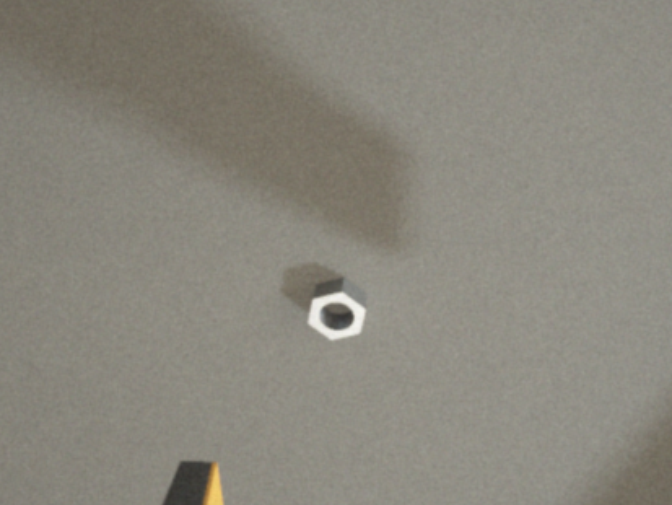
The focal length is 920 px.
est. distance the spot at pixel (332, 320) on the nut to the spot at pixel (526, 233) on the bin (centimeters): 3.9
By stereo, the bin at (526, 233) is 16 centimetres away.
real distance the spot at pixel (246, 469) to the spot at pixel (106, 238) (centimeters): 6.2
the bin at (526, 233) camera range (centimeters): 16
